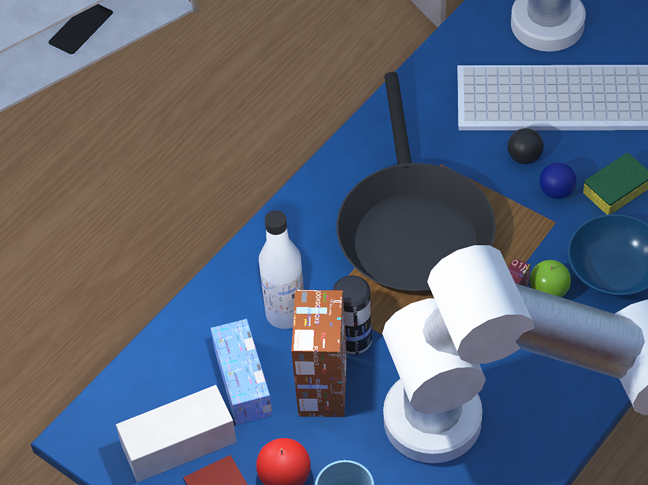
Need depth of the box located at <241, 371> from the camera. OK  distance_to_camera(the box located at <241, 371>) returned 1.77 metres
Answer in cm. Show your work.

Depth ~ 177.0 cm (as stated)
So the depth is 177.0 cm.
